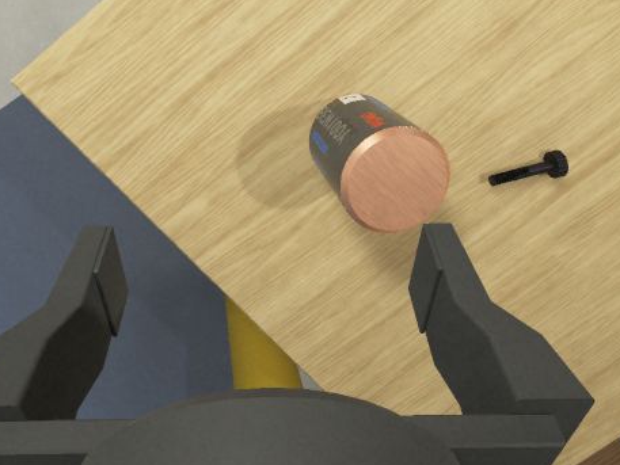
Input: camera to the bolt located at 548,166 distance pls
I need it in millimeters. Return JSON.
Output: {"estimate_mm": 481}
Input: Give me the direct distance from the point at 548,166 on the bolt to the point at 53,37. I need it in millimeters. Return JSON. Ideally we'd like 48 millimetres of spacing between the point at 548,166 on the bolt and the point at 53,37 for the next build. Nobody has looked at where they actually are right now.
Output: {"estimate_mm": 887}
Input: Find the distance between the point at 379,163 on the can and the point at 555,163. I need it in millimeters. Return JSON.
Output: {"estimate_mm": 215}
